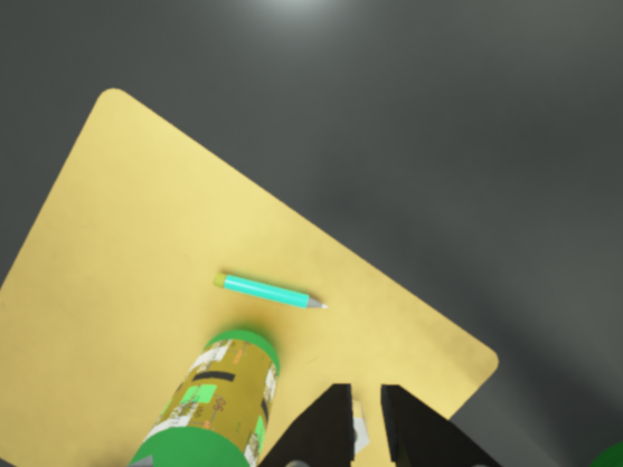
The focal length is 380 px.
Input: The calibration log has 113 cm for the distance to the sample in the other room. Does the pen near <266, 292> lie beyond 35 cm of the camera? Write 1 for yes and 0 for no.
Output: 0
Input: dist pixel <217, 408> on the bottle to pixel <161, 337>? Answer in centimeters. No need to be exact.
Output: 11 cm
